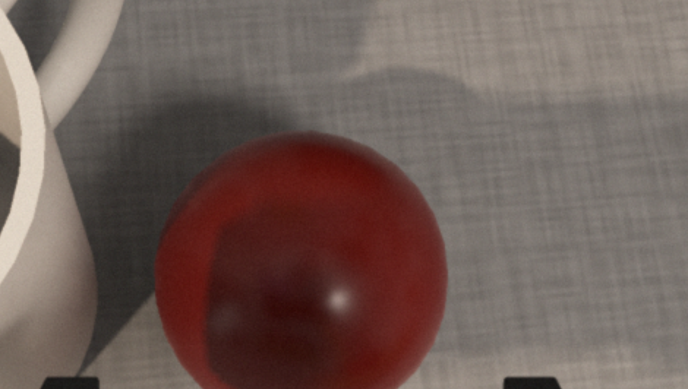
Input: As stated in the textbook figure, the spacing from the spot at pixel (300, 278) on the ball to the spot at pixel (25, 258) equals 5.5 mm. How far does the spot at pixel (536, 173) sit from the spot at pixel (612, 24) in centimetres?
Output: About 4.5 cm apart.
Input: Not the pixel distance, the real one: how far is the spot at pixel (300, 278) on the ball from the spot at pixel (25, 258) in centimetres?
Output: Roughly 5.5 cm. The 5.5 mm figure must have the wrong number or unit.
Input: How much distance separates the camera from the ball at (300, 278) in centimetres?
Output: Approximately 18.8 cm.
